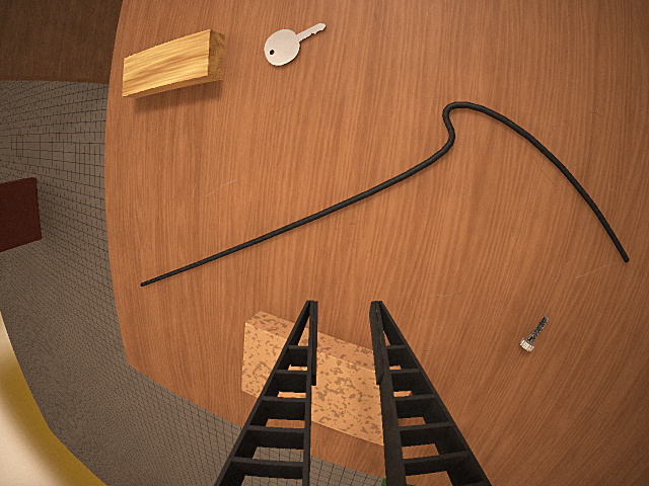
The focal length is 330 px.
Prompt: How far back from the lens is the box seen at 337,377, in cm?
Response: approx. 23.8 cm

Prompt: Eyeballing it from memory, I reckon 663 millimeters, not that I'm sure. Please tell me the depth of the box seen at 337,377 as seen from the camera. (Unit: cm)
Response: approx. 23.8 cm

